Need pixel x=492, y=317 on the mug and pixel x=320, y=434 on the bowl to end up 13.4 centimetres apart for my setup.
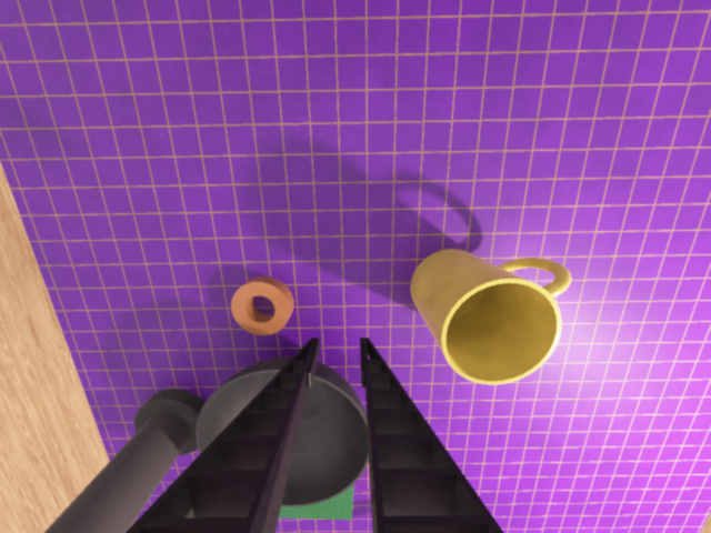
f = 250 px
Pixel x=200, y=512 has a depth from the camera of 7.2 centimetres.
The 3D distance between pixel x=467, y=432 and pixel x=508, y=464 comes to 8.8 centimetres.
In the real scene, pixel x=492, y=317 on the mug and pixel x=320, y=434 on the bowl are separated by 25.8 centimetres, point to point.
